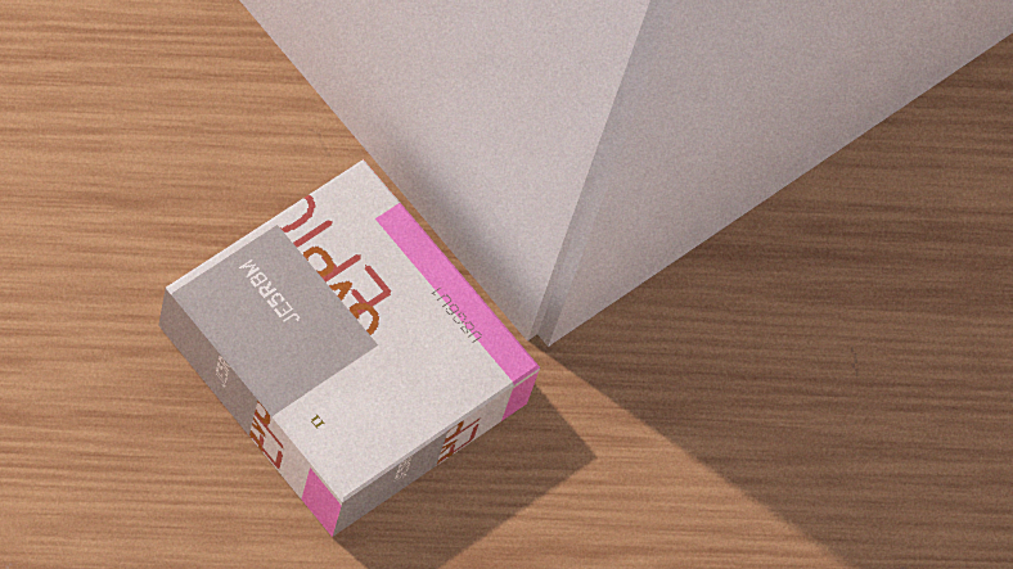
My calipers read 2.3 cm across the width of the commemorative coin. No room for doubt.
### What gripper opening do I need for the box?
My estimate is 6.8 cm.

